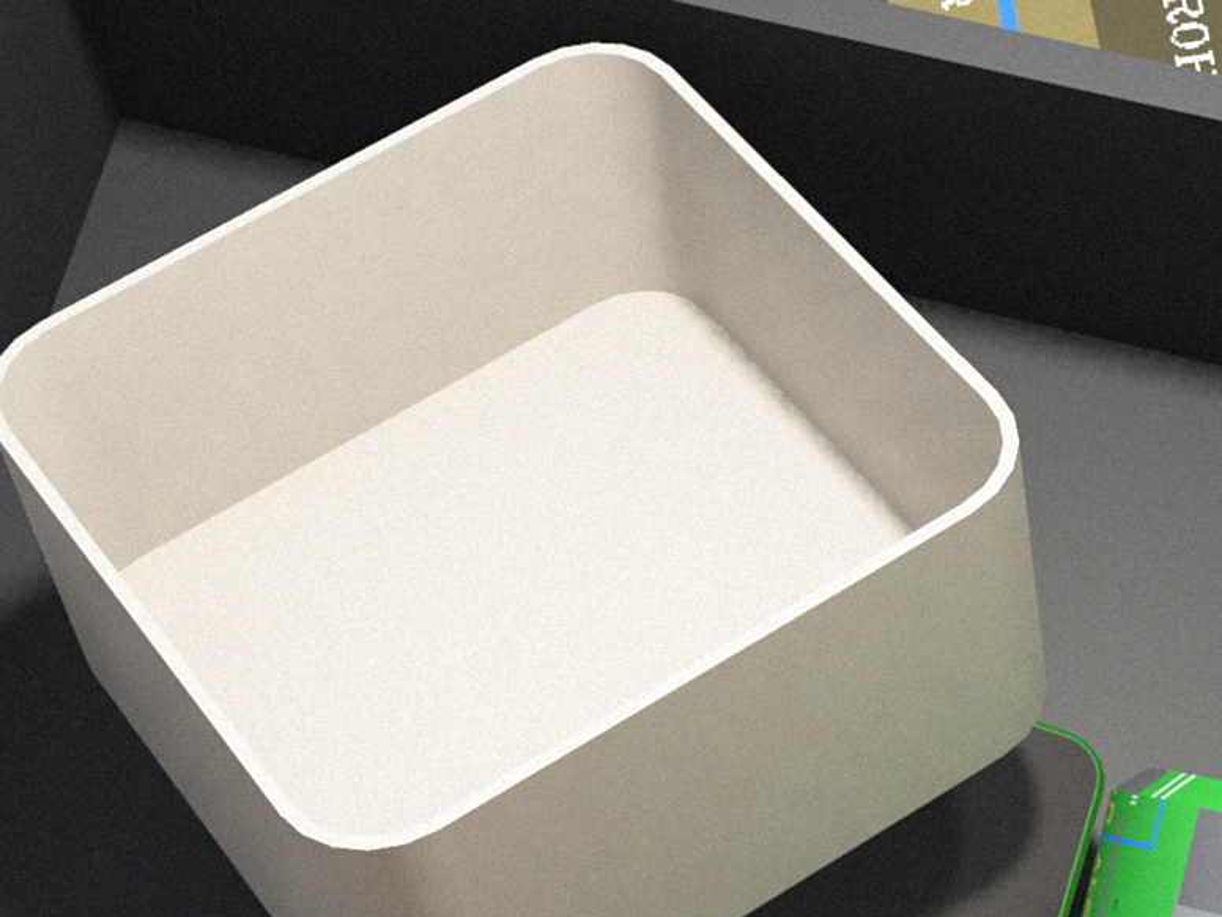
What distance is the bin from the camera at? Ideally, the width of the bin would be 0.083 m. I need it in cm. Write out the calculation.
Actual size ≈ 17.3 cm
Endpoints: (160, 762), (905, 302)
Size in the image = √((905 − 160)² + (762 − 302)²) = 876 px
Focal length ≈ 4040 px
Distance from the camera = focal length × actual size / size in the image = 4040 × 17.3 / 876 = 79.8 cm
